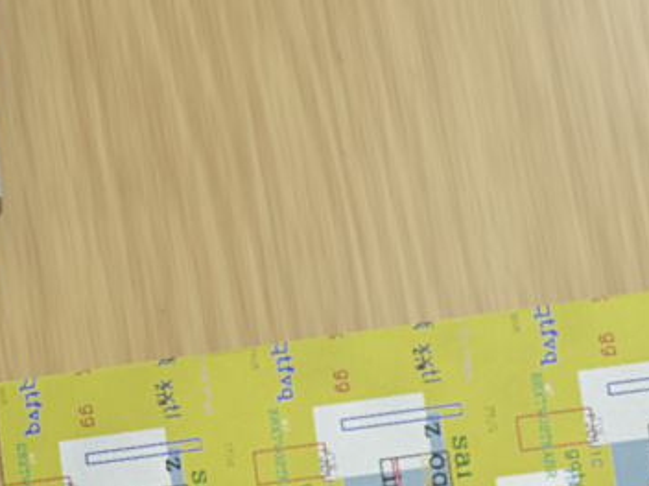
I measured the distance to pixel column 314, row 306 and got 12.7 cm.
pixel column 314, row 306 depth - 12.7 cm.
